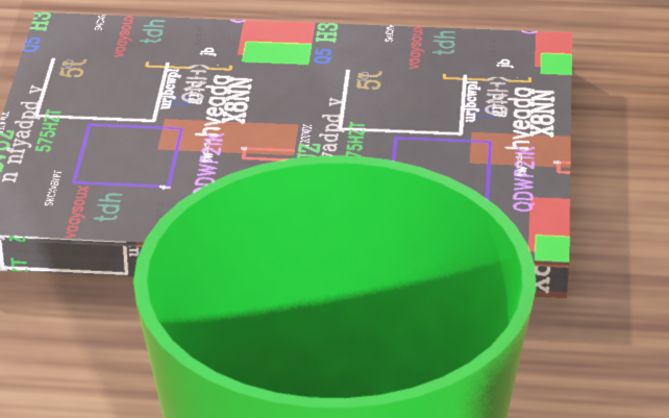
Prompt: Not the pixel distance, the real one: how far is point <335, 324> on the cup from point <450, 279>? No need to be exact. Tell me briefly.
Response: Looks like 0.04 m.

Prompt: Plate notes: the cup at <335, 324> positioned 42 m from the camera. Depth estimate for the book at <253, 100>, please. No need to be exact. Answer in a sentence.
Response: The book at <253, 100> sits about 0.8 m away.

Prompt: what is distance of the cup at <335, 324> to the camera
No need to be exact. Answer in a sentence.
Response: Roughly 0.63 m. The 42 m figure must have the wrong number or unit.

